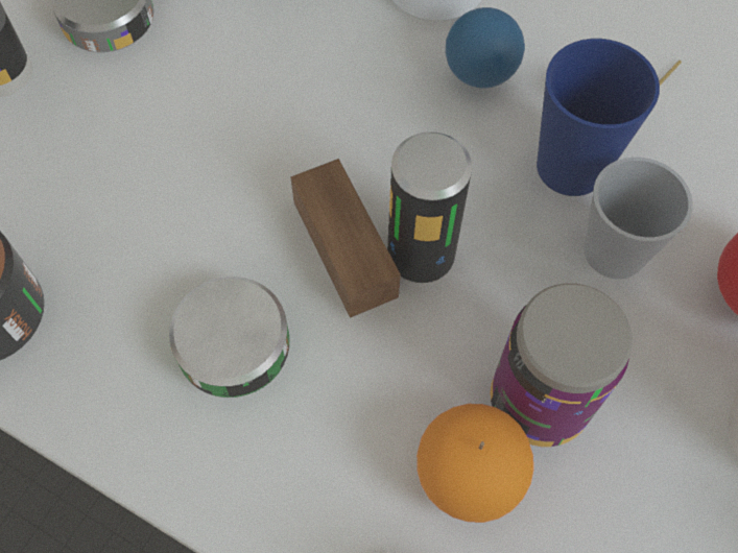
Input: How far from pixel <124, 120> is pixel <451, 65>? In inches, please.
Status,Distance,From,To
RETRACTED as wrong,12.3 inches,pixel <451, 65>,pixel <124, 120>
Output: 11.1
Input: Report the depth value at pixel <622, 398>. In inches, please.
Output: 26.1
